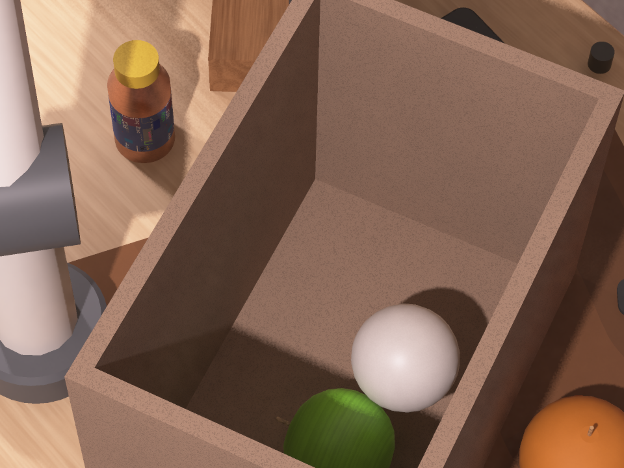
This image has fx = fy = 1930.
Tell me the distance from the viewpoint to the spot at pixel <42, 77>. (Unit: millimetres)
About 1379 mm.

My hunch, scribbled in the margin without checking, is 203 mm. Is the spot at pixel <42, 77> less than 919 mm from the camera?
No.

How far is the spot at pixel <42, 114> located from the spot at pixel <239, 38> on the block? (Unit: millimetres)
About 150 mm.

